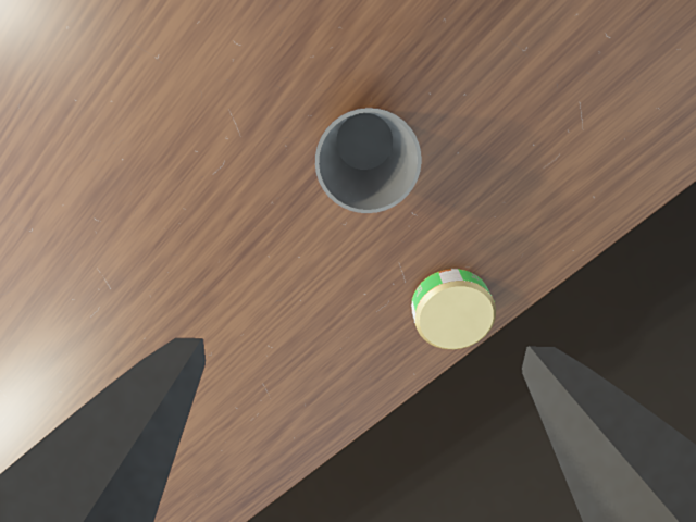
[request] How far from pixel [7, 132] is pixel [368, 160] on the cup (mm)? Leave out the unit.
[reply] 338
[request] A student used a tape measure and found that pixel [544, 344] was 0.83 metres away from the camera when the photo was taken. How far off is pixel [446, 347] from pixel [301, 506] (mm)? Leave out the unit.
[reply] 734
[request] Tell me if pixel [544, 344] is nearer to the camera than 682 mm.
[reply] nope
